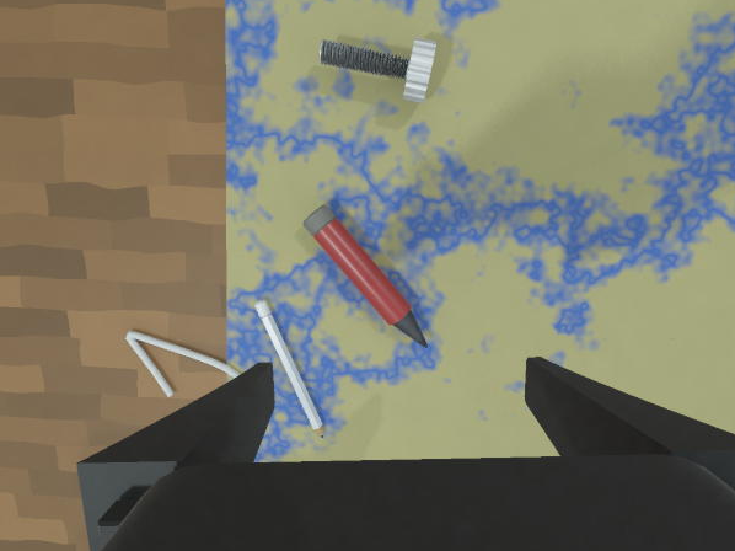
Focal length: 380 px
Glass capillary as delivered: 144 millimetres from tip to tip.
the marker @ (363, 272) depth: 211 millimetres
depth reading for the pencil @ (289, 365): 236 millimetres
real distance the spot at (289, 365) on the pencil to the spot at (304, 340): 18 millimetres
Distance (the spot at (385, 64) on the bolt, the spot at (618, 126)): 133 millimetres
